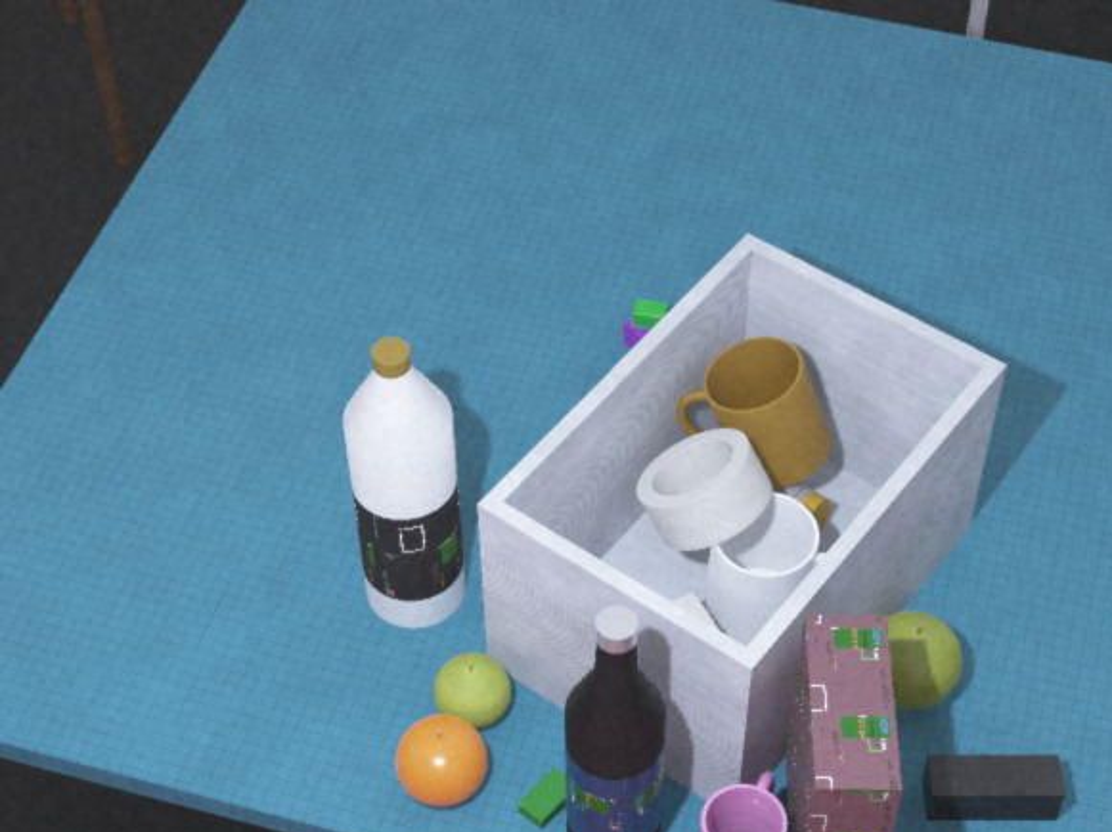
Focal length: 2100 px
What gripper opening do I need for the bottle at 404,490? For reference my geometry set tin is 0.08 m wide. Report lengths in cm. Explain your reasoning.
Depth ≈ 171.5 cm
Edges: (353, 489), (456, 475)
Apparent size = √((456 − 353)² + (489 − 475)²) = 104 px
Real size = depth × apparent size / focal length = 171.5 × 104 / 2100 = 8.5 cm
